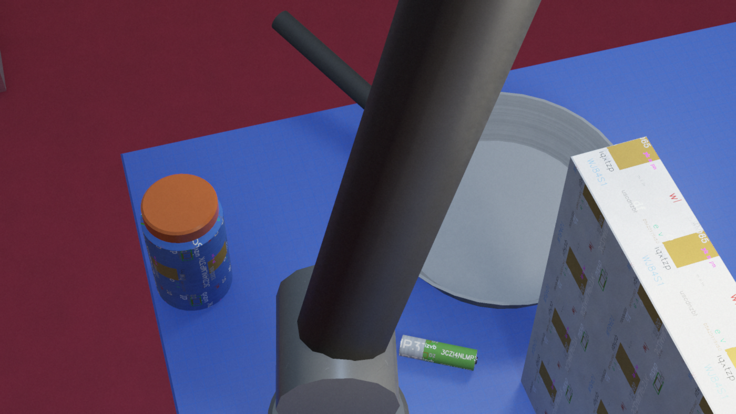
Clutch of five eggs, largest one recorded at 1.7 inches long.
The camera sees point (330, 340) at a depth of 32.2 inches.
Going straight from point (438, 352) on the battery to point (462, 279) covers 3.4 inches.
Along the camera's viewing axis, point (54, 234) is 78.7 inches out.
